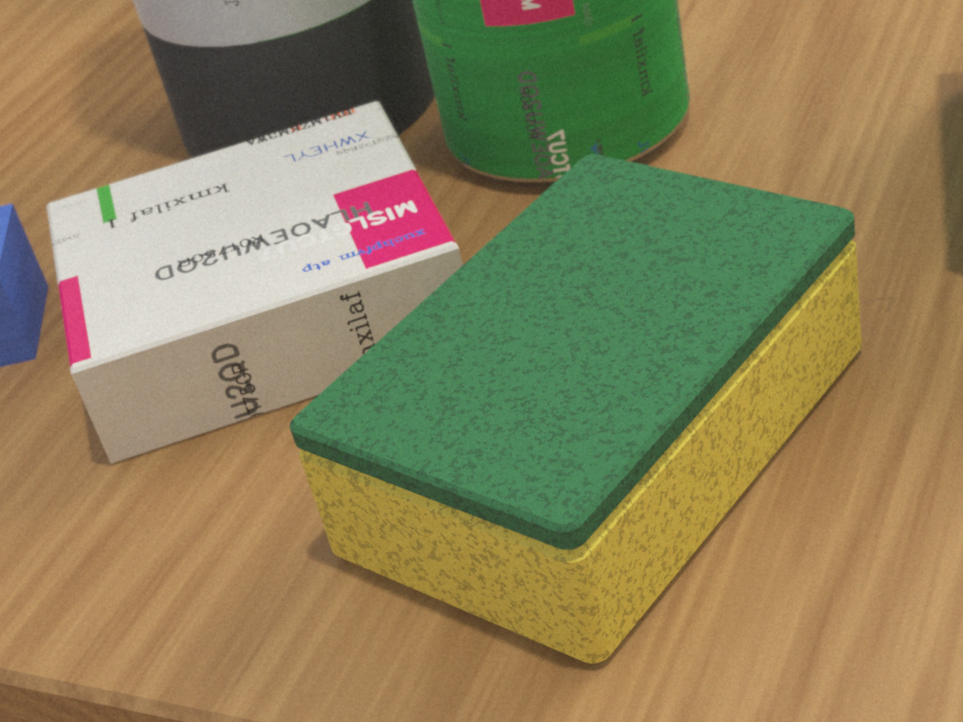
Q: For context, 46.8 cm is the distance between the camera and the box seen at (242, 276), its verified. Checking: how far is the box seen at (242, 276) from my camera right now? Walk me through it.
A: Depth = 46.8 cm (from the question)
Answer: 46.8 cm
